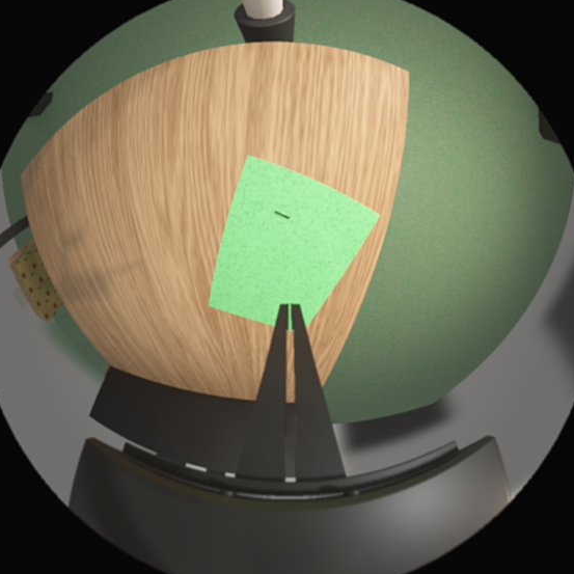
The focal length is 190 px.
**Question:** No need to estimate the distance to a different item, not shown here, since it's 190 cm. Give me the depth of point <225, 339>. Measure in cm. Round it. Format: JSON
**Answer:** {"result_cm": 48}

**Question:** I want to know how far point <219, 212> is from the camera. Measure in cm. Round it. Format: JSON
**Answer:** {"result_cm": 28}

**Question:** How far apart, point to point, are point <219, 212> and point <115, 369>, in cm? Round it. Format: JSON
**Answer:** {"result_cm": 115}

